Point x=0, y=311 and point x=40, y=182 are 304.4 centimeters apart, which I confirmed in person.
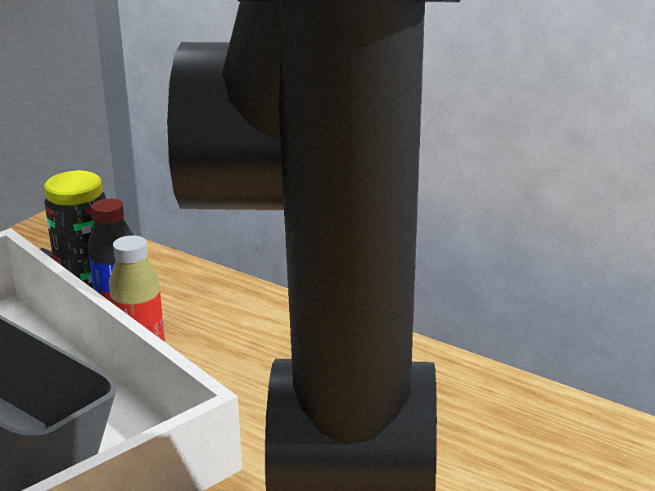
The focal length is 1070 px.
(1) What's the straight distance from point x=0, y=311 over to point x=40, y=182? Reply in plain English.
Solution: No need to estimate: it's 304.4 centimeters.
